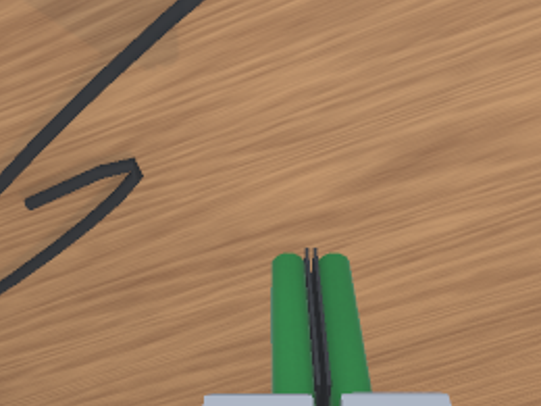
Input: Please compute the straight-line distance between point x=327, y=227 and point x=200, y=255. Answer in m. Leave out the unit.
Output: 0.047
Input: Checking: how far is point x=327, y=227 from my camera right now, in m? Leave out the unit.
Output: 0.2
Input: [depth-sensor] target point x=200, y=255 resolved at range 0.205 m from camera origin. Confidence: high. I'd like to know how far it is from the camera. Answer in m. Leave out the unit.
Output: 0.205
